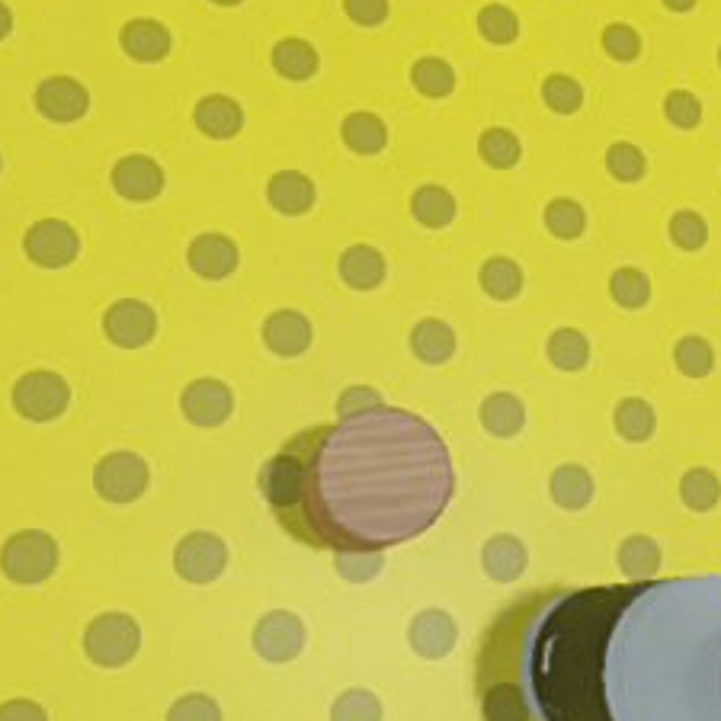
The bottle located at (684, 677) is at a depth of 28 centimetres.
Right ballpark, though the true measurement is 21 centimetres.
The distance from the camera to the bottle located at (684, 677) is 21 centimetres.
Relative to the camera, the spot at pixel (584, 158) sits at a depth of 33 centimetres.
